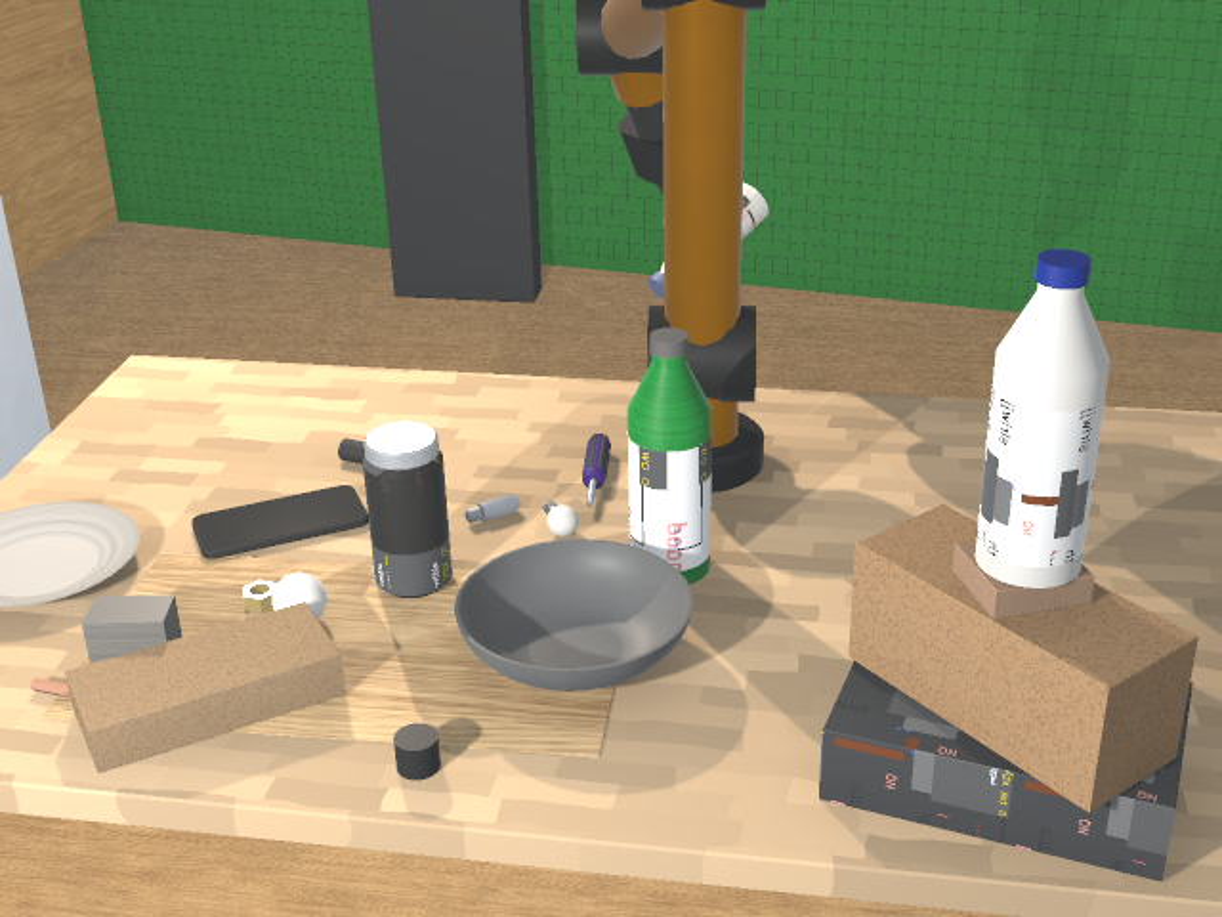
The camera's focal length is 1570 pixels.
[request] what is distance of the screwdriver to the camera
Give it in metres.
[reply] 1.44 metres
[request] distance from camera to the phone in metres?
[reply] 1.38 metres
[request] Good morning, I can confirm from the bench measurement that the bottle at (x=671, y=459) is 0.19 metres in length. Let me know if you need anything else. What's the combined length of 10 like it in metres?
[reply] 1.9 metres
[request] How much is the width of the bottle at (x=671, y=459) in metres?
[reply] 0.06 metres
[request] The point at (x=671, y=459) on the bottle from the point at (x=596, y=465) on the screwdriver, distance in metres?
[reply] 0.21 metres
